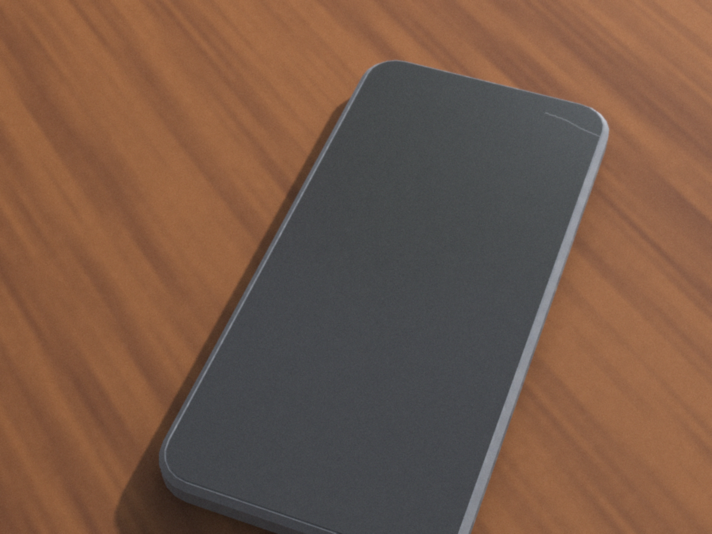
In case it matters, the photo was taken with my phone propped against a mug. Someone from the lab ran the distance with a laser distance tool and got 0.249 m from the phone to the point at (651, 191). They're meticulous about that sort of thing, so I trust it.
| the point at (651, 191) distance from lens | 0.249 m |
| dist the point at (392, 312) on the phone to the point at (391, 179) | 0.032 m |
